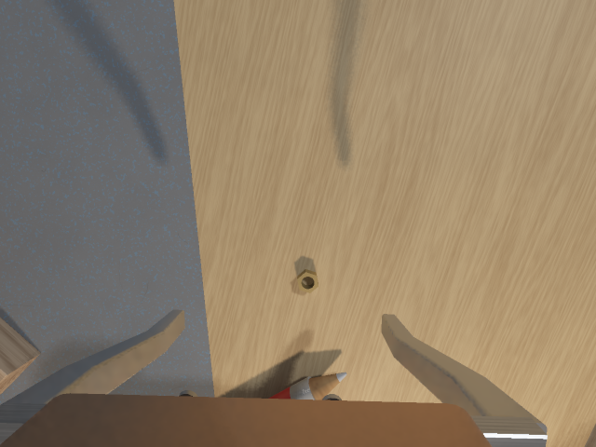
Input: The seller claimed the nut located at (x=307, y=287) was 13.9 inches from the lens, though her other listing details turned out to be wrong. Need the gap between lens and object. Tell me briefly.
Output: Somewhere near 7.4 inches.
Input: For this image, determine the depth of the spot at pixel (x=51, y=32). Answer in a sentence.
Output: I'd estimate 6.8 inches.
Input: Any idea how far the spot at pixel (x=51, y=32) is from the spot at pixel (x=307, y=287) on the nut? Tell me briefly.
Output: 8.8 inches
